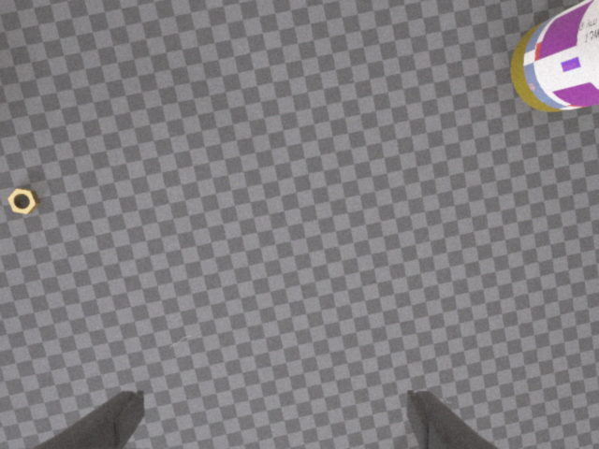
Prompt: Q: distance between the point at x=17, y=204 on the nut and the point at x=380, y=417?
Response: 25 centimetres.

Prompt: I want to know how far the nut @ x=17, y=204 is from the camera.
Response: 27.6 centimetres.

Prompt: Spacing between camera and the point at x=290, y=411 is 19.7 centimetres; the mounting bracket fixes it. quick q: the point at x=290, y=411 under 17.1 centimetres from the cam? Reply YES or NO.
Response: NO.

